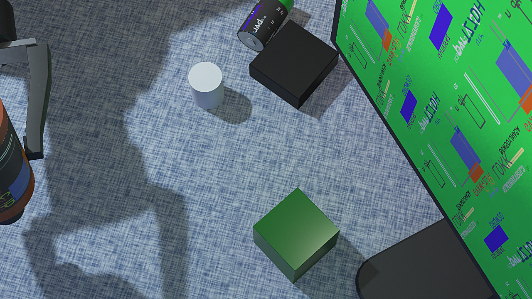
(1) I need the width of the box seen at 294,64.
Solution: 6.5 centimetres
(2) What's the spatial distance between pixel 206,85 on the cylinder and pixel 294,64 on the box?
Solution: 9.1 centimetres
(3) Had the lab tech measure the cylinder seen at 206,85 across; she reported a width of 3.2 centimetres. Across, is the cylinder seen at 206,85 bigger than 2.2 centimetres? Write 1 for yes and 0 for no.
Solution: 1
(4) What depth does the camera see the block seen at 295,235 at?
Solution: 67.5 centimetres
